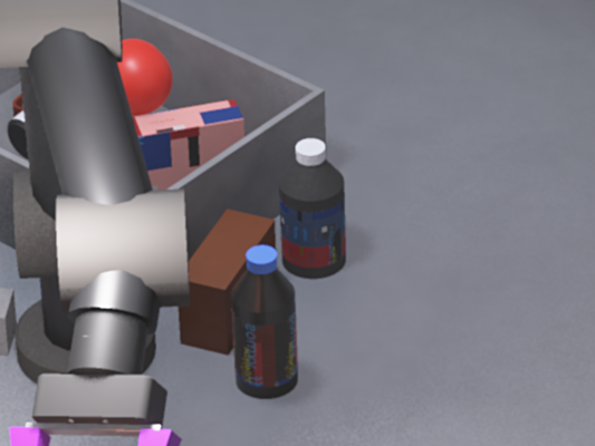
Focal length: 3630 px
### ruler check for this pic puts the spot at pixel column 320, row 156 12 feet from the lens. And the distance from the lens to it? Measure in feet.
12 feet

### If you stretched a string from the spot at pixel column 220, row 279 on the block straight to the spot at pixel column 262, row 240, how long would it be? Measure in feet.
approximately 0.3 feet

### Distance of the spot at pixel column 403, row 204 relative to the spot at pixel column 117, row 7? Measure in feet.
approximately 2 feet

